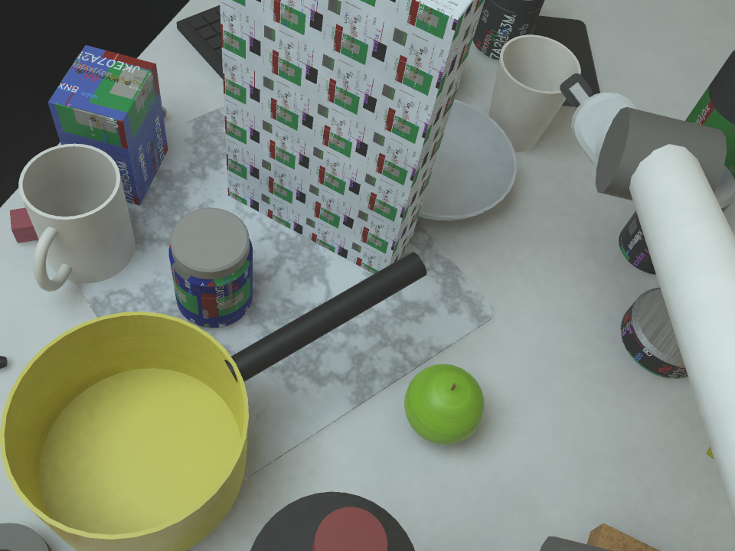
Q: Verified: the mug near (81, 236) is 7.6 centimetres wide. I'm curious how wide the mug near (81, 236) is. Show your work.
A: Real size = 7.6 cm (from the question)
No estimate is needed, so the answer is 7.6 cm.
